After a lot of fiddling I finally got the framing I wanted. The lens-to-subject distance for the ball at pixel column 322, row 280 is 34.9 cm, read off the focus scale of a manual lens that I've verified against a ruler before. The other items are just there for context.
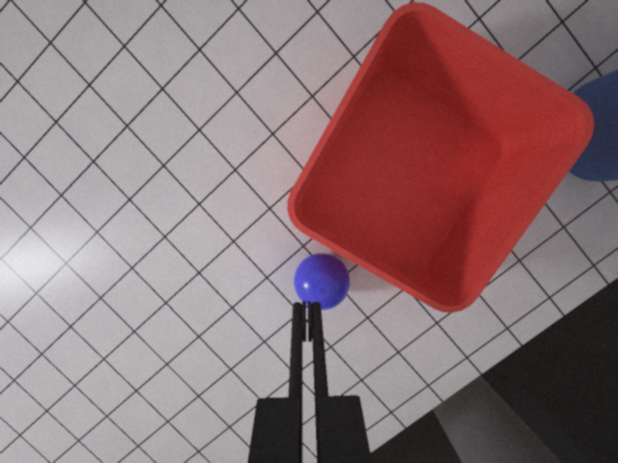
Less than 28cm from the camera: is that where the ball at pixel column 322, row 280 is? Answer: no
